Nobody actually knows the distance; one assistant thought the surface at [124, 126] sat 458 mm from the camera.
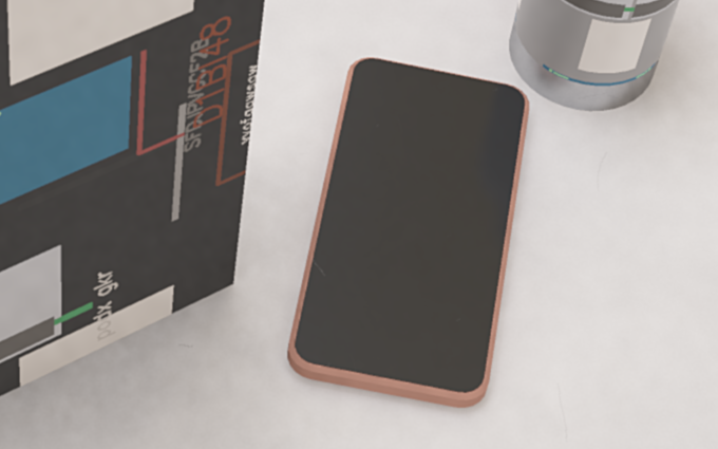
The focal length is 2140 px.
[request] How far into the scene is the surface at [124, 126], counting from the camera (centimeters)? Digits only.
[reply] 64
